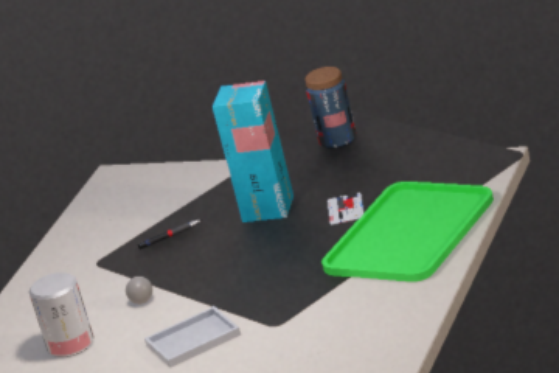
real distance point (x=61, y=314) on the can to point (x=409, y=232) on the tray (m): 0.56
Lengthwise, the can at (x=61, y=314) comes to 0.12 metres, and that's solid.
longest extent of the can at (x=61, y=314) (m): 0.12
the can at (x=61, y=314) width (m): 0.07
